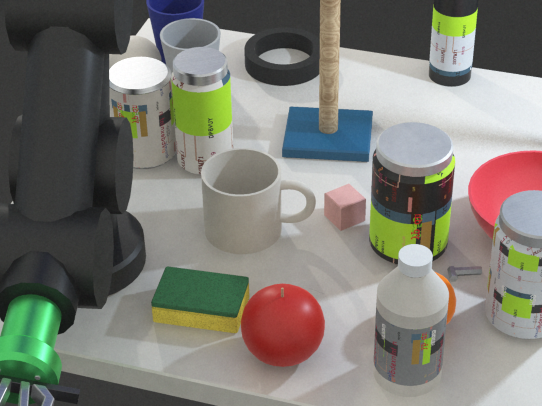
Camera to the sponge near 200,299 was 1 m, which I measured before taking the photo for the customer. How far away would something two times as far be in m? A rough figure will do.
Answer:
That comes to 2 m.
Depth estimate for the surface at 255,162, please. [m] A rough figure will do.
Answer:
Depth: 1.1 m.
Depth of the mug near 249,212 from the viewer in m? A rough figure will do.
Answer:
Depth: 1 m.
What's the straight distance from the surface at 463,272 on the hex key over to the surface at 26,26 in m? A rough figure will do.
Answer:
I get 0.4 m.
